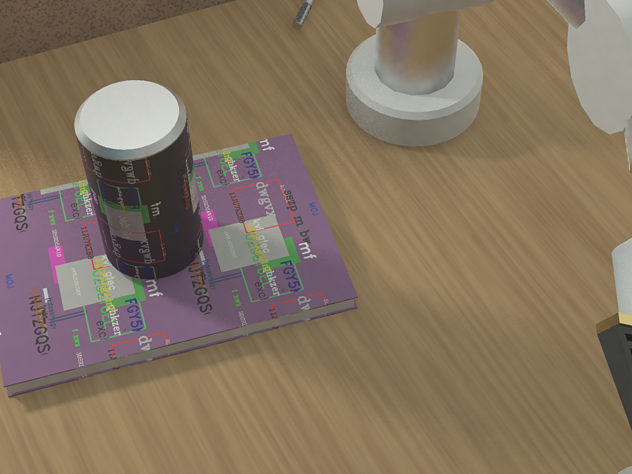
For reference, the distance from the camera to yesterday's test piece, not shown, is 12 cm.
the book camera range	72.2 cm.
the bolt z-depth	90.8 cm.
